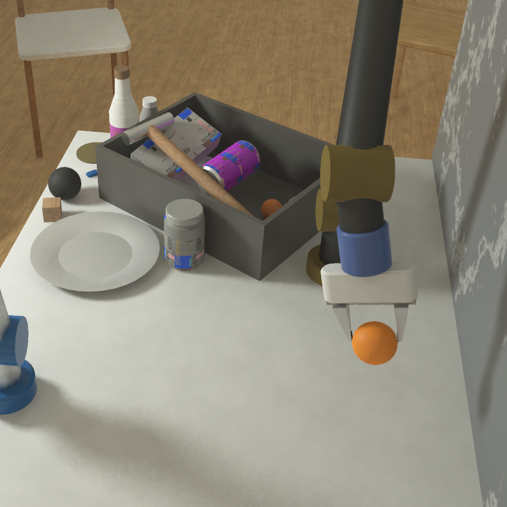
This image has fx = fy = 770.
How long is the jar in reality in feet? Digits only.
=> 0.4
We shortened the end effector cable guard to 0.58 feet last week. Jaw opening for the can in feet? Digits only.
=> 0.2
